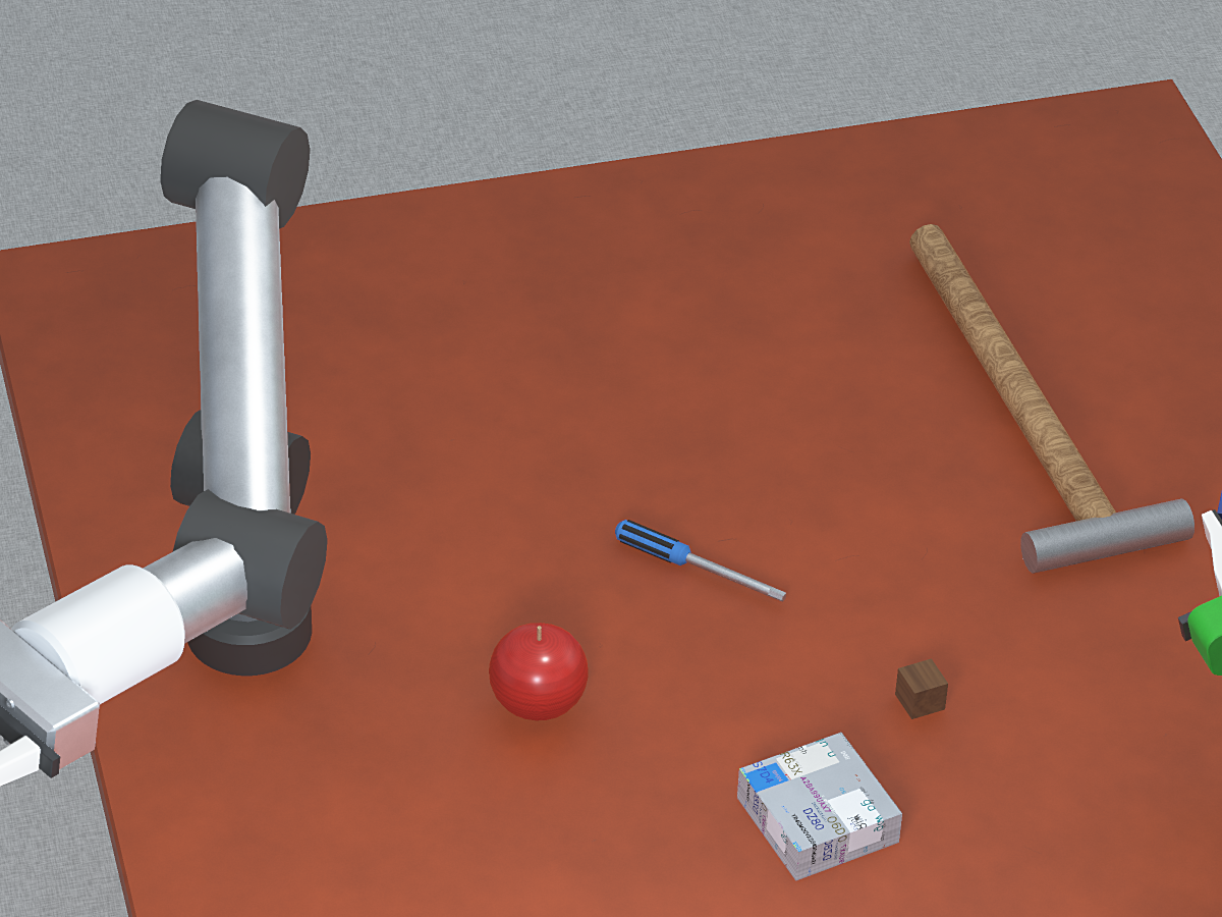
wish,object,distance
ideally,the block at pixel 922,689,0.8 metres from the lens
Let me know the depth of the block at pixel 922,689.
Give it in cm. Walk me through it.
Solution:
Real size ≈ 3.4 cm
Edge pixels: (896, 696), (947, 681)
Size in the image = √((947 - 896)² + (696 - 681)²) = 53 px
Focal length ≈ 3820 px
Depth = focal length × real size / size in the image = 3820 × 3.4 / 53 = 245.1 cm
